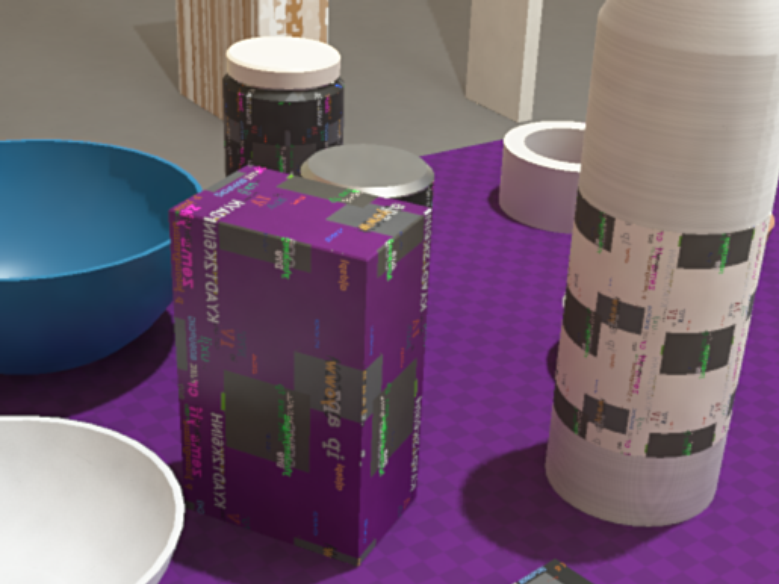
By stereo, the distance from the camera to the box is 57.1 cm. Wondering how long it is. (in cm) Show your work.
Depth = 57.1 cm (your figure)
Opposite edges: (281, 541), (302, 178)
Size in pixels = sqrt((302 - 281)**2 + (541 - 178)**2) = 364 px
Focal length ~ 1270 px
True size = depth * size in pixels / focal length = 57.1 * 364 / 1270 = 16.4 cm
